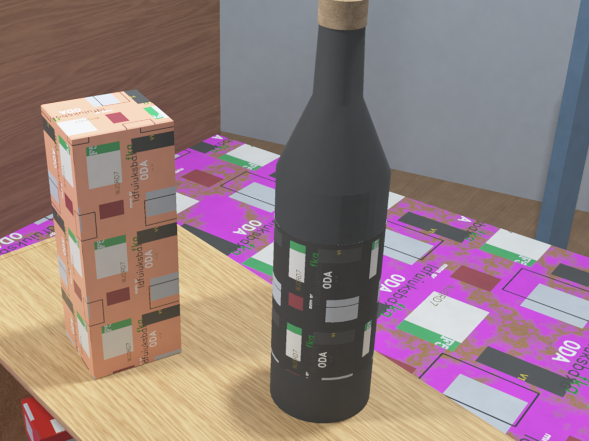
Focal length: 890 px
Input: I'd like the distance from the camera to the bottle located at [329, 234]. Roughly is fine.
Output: 22 inches, roughly.
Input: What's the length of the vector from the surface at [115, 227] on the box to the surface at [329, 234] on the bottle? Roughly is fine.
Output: I'd say 6 inches.
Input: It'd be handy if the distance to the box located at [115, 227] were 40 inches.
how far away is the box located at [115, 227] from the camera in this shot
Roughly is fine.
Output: 25 inches, roughly.
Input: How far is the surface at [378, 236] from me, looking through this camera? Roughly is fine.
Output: Around 23 inches.
